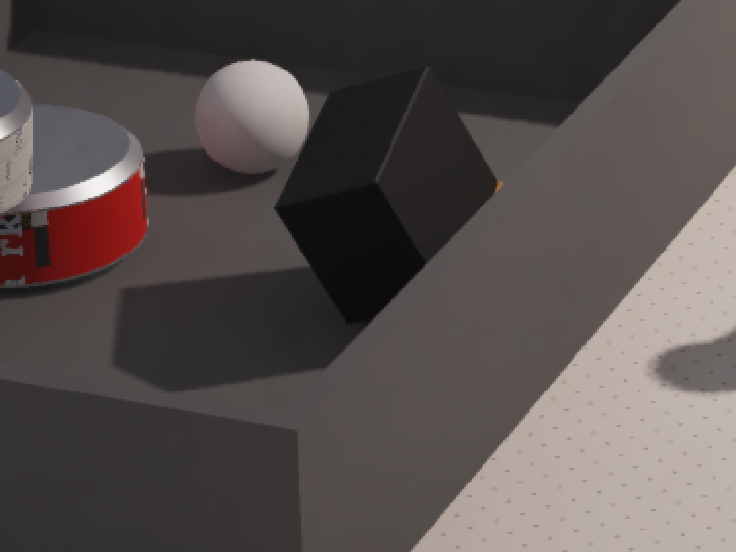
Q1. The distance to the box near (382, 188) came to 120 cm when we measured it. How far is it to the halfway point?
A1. 60 cm

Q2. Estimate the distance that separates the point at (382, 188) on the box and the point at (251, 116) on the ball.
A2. around 14.2 cm

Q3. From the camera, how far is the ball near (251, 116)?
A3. around 133.2 cm

